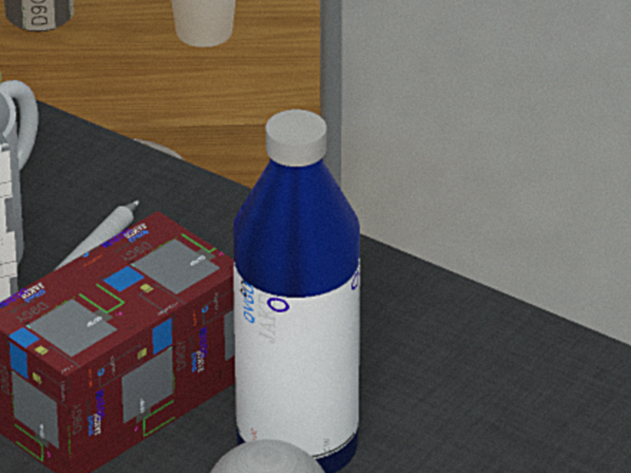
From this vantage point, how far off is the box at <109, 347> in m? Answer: around 1.9 meters
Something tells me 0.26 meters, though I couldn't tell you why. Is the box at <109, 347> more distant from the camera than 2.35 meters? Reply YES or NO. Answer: NO
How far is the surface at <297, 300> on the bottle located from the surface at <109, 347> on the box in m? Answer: around 0.11 meters
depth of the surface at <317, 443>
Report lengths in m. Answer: around 1.92 meters
